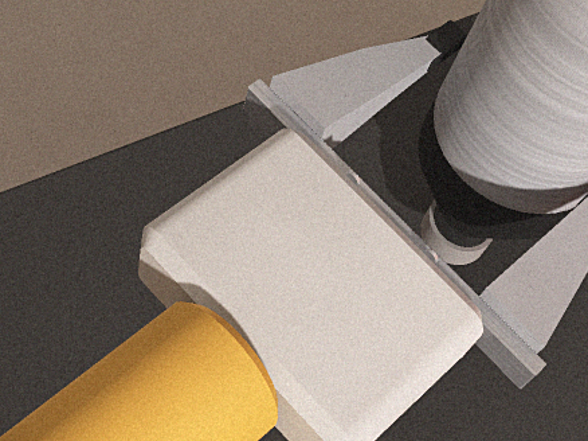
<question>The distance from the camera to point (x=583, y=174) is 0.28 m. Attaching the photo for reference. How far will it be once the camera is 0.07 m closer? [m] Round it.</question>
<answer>It works out to 0.21 m.</answer>
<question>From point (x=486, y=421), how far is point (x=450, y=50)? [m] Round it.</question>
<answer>0.14 m</answer>
